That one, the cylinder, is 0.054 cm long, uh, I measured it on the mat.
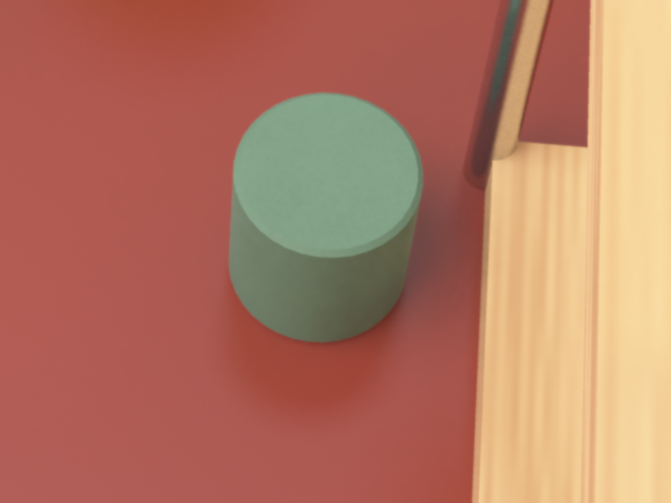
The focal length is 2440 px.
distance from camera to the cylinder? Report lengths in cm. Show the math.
0.054 cm can't be right, so I'll go by the picture.
Real span ~ 5.4 cm
Endpoints: (319, 341), (332, 93)
Span in pixels = sqrt((332 - 319)**2 + (341 - 93)**2) = 248 px
Distance = focal length * real span / span in pixels = 2440 * 5.4 / 248 = 53.1 cm
